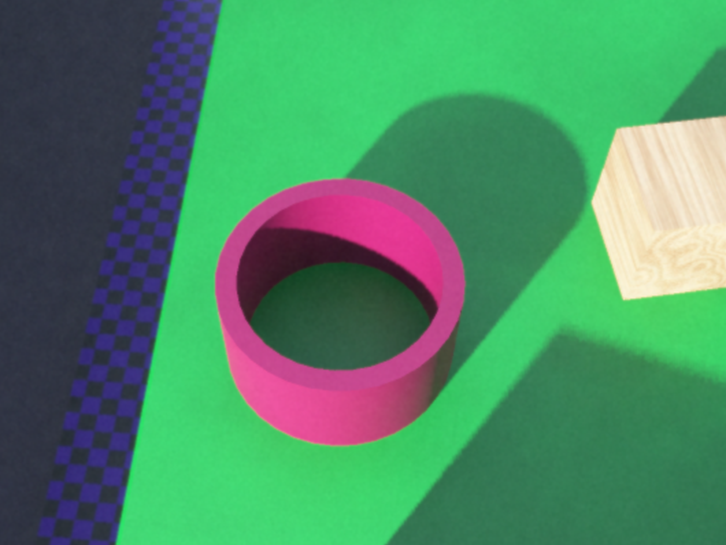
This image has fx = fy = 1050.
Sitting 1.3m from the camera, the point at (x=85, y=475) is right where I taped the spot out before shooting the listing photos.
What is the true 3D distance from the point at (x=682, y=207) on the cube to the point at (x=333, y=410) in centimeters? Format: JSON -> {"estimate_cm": 14.9}
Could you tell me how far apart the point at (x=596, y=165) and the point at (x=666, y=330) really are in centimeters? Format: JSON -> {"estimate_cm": 8.5}
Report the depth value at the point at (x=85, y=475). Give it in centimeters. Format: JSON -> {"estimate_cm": 130}
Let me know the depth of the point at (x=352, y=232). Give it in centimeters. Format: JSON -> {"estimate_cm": 41.1}
